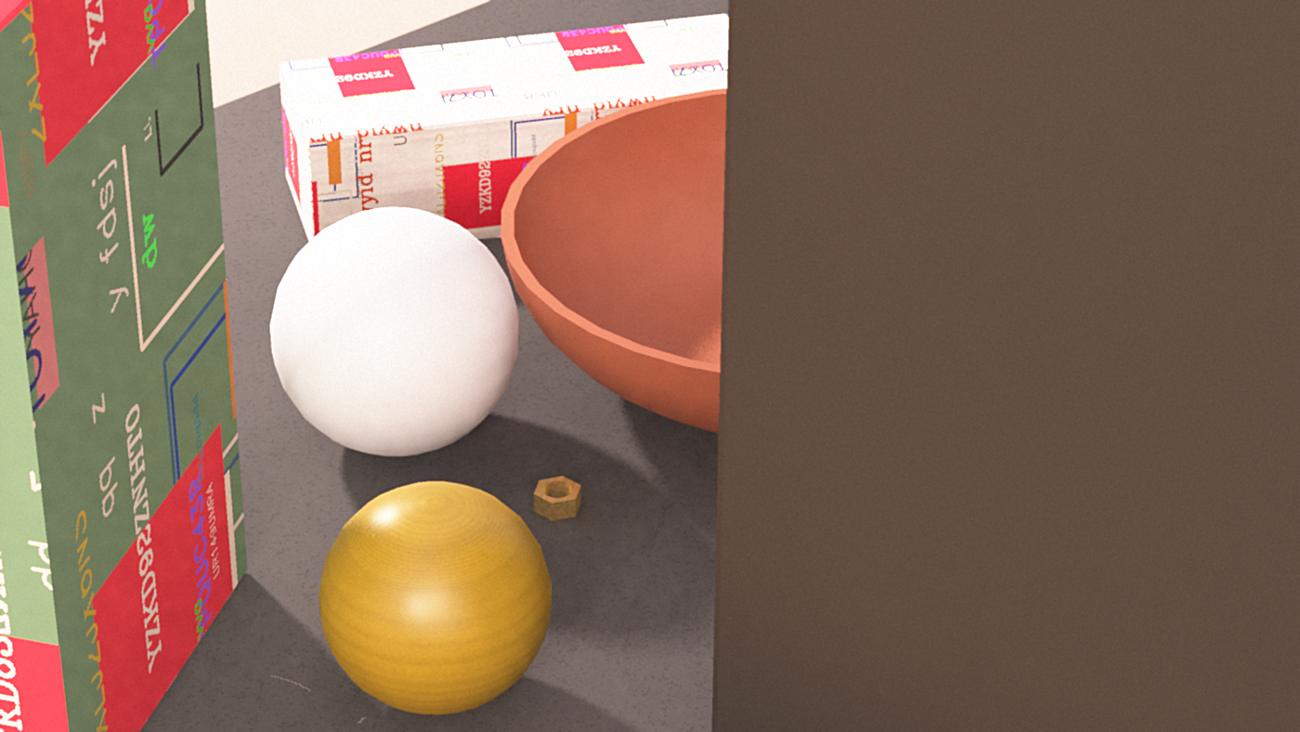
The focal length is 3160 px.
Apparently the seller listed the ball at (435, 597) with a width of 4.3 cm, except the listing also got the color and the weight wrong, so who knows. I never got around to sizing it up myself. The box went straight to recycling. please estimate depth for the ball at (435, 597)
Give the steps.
Actual size ≈ 4.7 cm
Edge pixels: (318, 597), (551, 597)
Apparent size = 551 - 318 = 233 px
Distance from the camera = focal length × actual size / apparent size = 3160 × 4.7 / 233 = 63.7 cm
